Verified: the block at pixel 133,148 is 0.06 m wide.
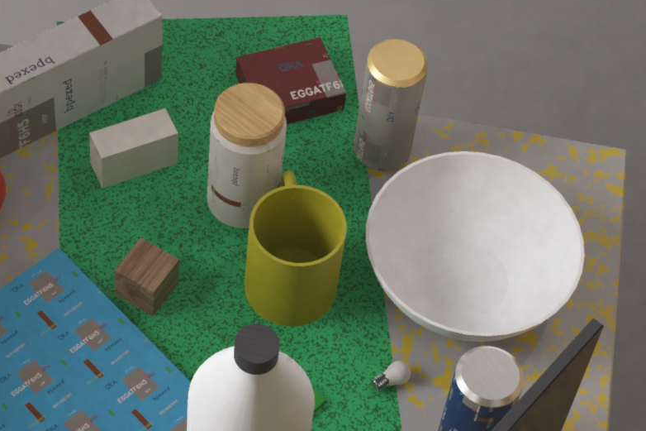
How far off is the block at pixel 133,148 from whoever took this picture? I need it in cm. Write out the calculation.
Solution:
Physical span ≈ 6.0 cm (given)
Endpoints: (125, 121), (143, 174)
Span in the image = √((143 − 125)² + (174 − 121)²) = 56 px
Focal length ≈ 1820 px
Depth = focal length × physical span / span in the image = 1820 × 6.0 / 56 = 195.0 cm
